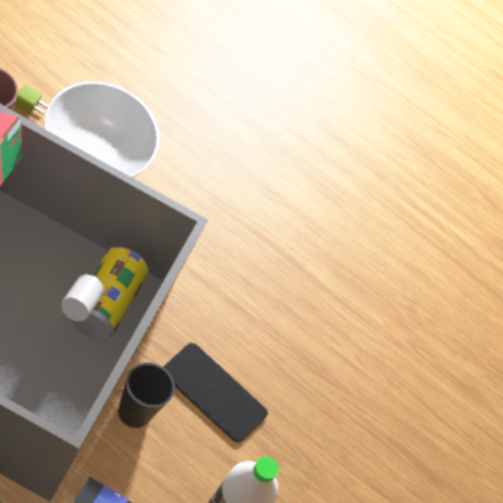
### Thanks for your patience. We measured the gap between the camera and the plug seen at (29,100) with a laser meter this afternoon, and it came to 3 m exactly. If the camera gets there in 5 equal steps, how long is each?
0.6 m

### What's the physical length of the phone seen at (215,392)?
~0.16 m

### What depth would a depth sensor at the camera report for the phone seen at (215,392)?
~2.85 m

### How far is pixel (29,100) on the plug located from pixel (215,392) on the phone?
~0.56 m

